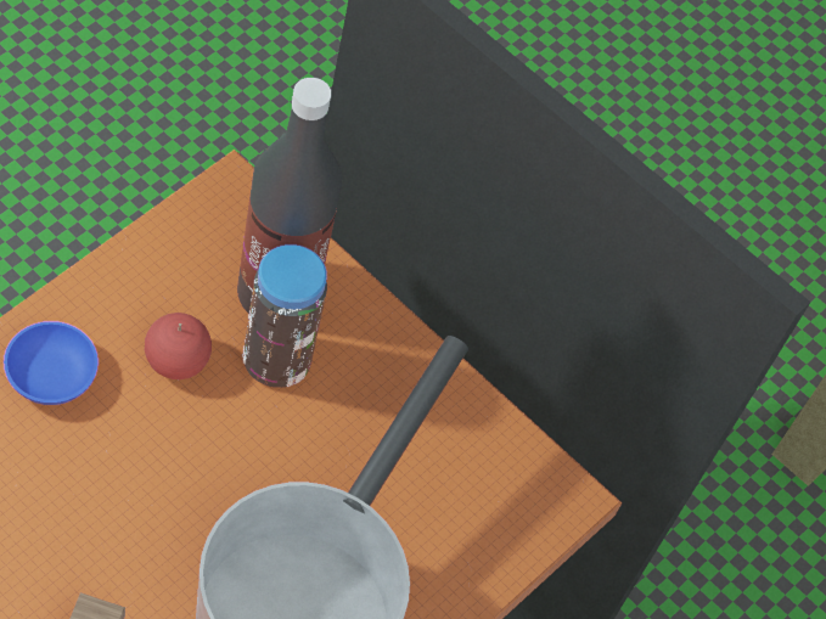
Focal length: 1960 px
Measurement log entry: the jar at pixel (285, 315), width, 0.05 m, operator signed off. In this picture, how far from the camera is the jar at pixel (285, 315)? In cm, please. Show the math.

Physical span = 5.0 cm, as given
Edges: (249, 310), (319, 321)
Span in pixels = sqrt((319 - 249)^2 + (321 - 310)^2) = 71 px
Distance from the camera = focal length * physical span / span in pixels = 1960 * 5.0 / 71 = 138.0 cm
